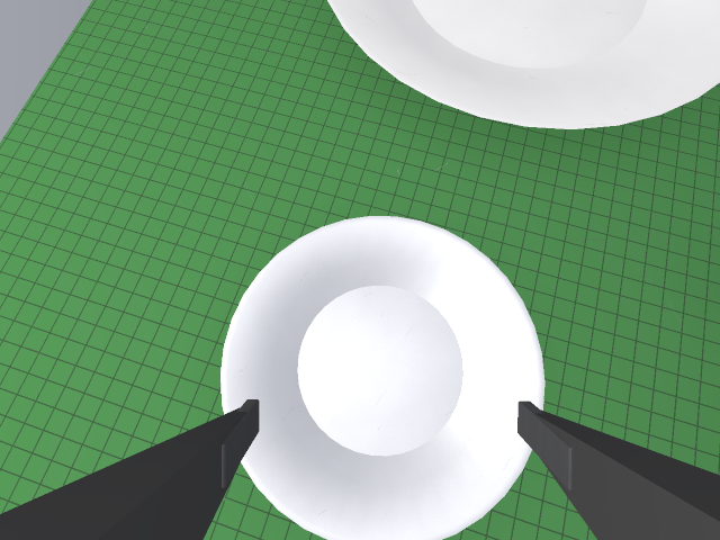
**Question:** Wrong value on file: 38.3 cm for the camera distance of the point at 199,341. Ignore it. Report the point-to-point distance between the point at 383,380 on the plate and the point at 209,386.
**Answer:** 8.4 cm

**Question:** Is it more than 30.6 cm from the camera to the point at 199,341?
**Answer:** no

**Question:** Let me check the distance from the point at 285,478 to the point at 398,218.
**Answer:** 12.6 cm

